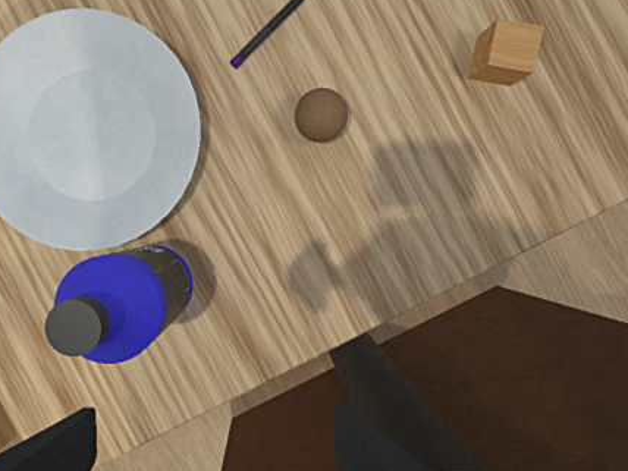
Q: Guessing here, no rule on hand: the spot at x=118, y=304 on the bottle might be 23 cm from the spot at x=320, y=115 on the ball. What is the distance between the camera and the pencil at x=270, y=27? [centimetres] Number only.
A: 37.4
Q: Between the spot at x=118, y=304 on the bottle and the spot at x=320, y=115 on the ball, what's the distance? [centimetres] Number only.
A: 20.3
